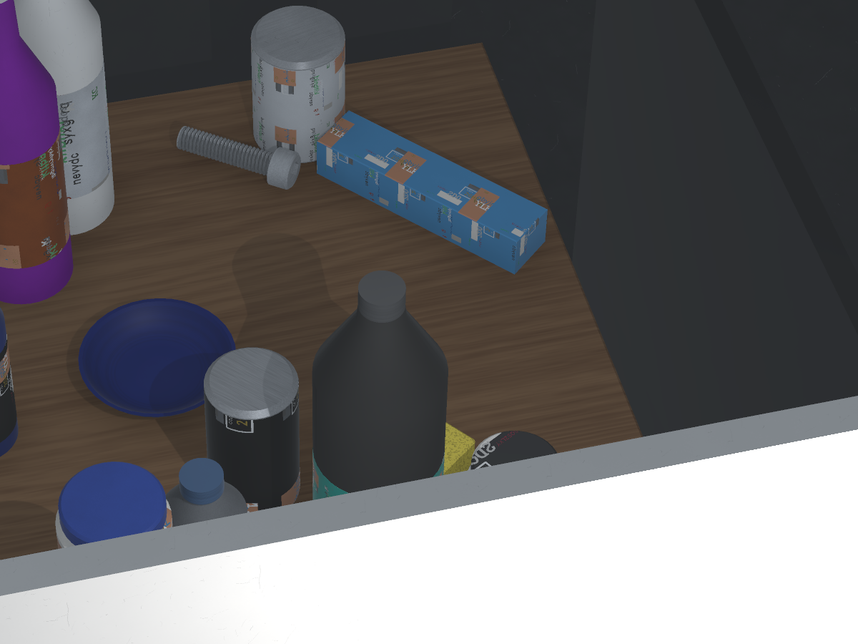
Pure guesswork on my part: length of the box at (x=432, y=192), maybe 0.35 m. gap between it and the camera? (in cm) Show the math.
Actual span ≈ 19.6 cm
Edges: (321, 137), (540, 246)
Span in pixels = √((540 − 321)² + (246 − 137)²) = 245 px
Focal length ≈ 2850 px
Depth = focal length × actual span ÷ span in pixels = 2850 × 19.6 ÷ 245 = 228.0 cm
